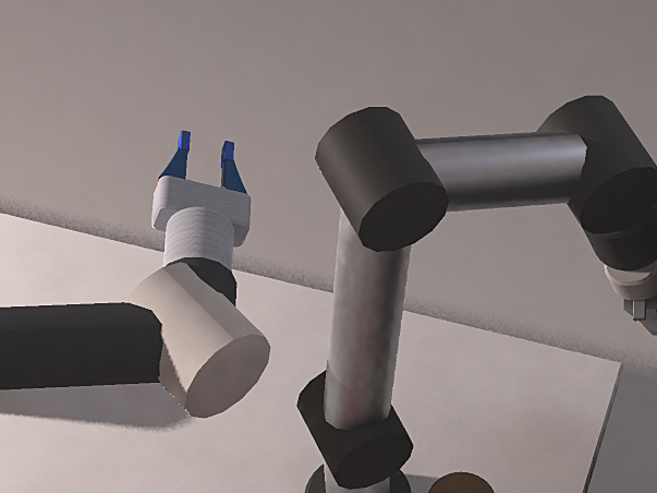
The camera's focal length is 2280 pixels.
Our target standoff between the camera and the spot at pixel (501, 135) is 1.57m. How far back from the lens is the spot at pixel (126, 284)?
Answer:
About 2.47m from the camera.
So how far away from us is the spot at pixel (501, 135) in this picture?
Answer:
It's 1.92m away.
